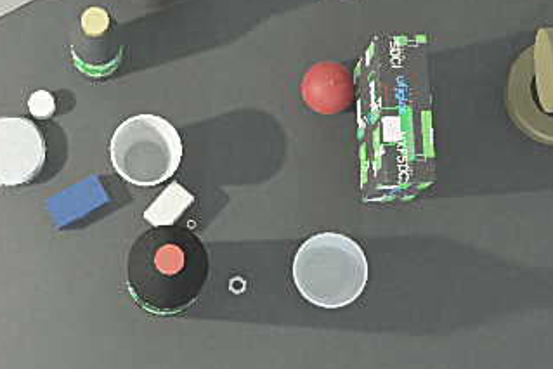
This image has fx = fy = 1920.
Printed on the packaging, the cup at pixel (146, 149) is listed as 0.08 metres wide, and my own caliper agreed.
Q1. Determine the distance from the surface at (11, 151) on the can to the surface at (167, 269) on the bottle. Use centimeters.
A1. 35 centimeters

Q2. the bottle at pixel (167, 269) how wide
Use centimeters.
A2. 8 centimeters

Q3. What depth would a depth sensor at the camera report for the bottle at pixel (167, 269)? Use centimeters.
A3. 193 centimeters

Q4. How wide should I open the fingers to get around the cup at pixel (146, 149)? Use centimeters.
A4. 8 centimeters

